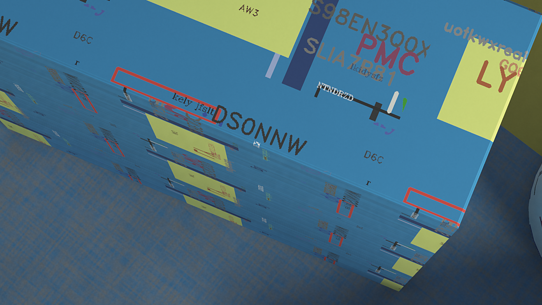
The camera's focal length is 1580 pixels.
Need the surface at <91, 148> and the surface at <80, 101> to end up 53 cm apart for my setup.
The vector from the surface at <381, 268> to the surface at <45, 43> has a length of 19 cm.
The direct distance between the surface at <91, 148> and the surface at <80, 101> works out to 10.8 cm.
